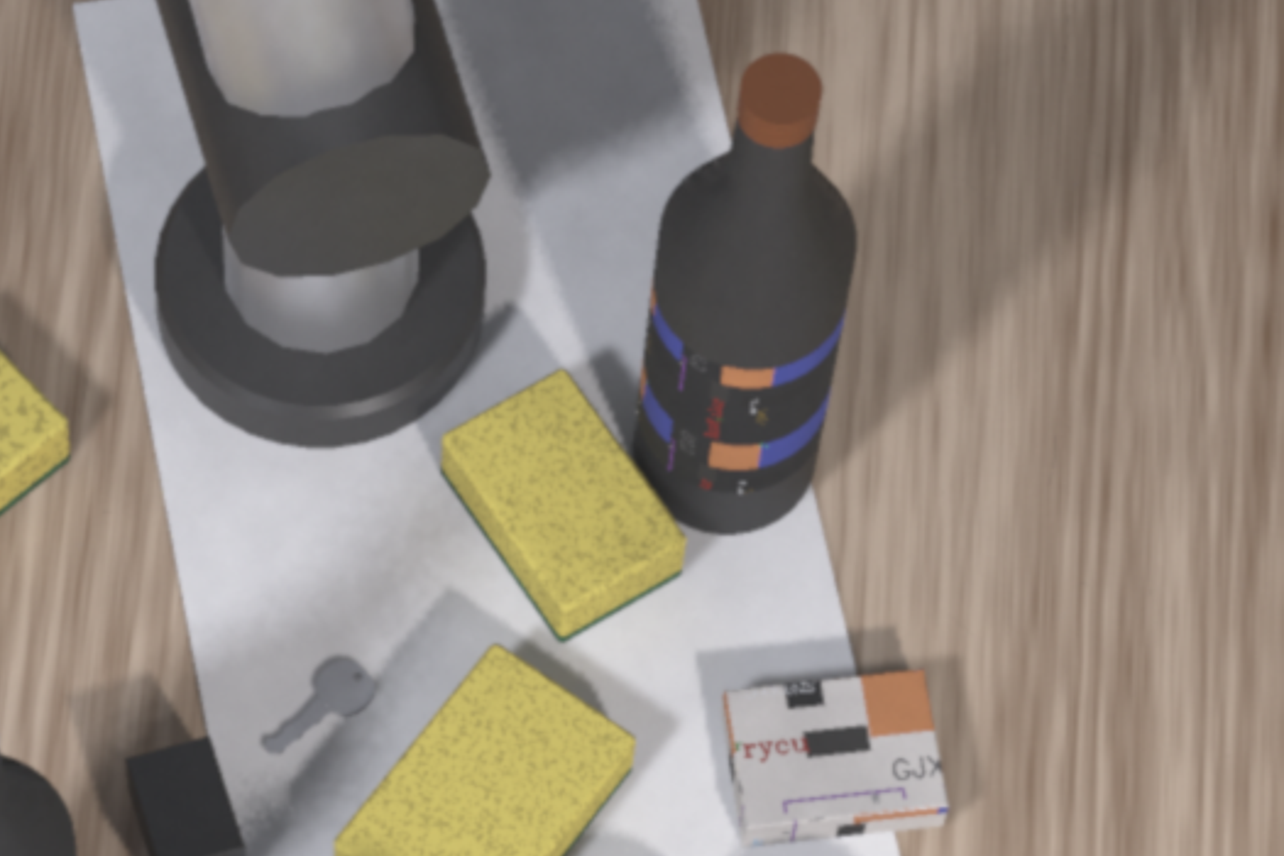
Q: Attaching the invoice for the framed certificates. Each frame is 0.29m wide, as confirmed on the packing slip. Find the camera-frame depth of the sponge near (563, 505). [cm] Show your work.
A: Actual span ≈ 9.8 cm
Opposite edges: (494, 407), (632, 603)
Span in the image = √((632 - 494)² + (603 - 407)²) = 240 px
Focal length ≈ 5590 px
Distance = focal length × actual span / span in the image = 5590 × 9.8 / 240 = 228.3 cm
